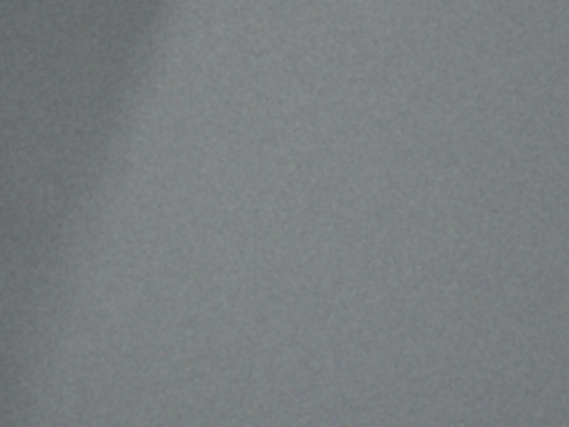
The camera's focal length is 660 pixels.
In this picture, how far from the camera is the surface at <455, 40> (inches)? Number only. 8.7
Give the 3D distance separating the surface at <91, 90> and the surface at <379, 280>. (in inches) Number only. 4.4
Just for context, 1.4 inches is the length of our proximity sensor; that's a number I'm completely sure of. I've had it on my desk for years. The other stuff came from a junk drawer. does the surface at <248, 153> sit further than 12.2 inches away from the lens no
